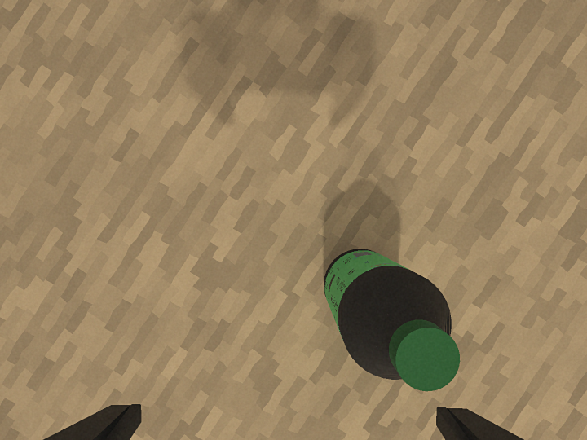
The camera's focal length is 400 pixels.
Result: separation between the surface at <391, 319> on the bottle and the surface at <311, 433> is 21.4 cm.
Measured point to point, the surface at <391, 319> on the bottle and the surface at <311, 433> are 21.4 cm apart.
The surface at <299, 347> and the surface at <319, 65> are 25.2 cm apart.
